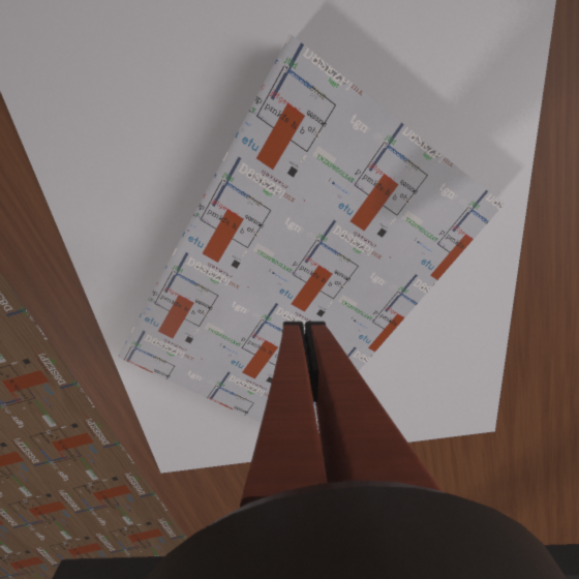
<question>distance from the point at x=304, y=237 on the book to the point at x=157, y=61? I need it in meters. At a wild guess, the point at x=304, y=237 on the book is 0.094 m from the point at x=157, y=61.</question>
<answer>0.12 m</answer>
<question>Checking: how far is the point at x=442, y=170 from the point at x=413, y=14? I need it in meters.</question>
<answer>0.079 m</answer>
